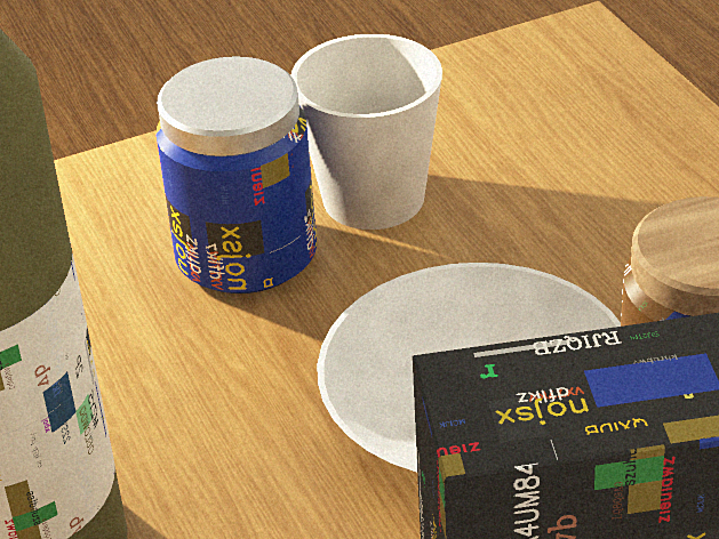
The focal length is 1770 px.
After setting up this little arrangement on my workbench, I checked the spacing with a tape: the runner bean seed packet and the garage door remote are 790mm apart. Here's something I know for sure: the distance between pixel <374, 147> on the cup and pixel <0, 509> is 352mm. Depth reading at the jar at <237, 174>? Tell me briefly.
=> The camera is separated from the jar at <237, 174> by 1027mm.
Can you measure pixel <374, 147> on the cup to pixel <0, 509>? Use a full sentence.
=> A straight line from pixel <374, 147> on the cup to pixel <0, 509> would be 352mm long.
